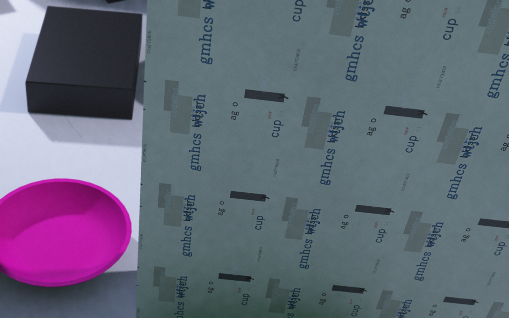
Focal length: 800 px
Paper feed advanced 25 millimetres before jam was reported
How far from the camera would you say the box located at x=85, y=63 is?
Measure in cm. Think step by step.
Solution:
Physical size ≈ 7.6 cm
Edges: (32, 58), (138, 67)
Size in pixels = √((138 - 32)² + (67 - 58)²) = 106 px
Distance = focal length × physical size / size in pixels = 800 × 7.6 / 106 = 57.4 cm
